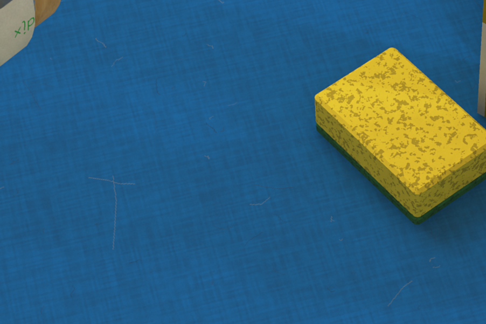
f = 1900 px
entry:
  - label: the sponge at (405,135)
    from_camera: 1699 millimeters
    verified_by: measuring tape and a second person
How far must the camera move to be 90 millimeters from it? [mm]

1609 millimeters.

